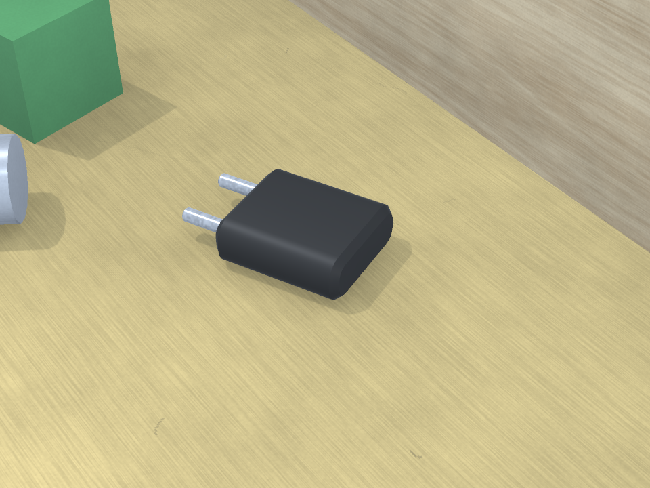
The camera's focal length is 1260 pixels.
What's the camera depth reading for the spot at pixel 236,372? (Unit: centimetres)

33.5 centimeters

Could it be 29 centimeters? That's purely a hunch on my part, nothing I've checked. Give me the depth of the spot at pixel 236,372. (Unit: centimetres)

33.5 centimeters

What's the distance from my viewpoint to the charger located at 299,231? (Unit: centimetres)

35.6 centimeters

